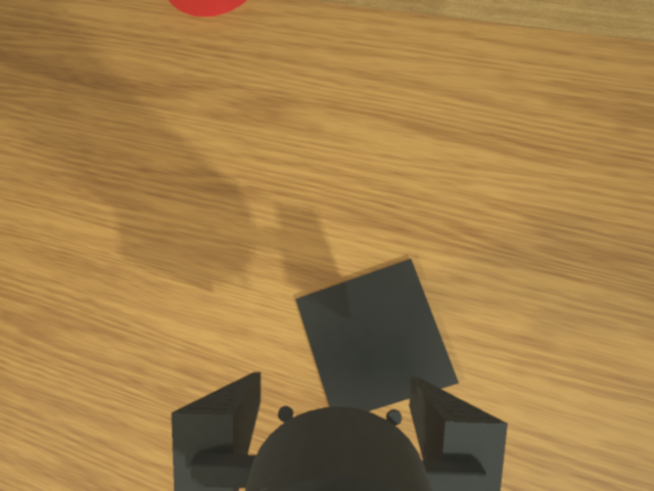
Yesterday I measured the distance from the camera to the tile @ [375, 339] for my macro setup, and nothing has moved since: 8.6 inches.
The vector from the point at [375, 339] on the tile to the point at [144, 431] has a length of 6.4 inches.
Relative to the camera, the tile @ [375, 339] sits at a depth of 8.6 inches.
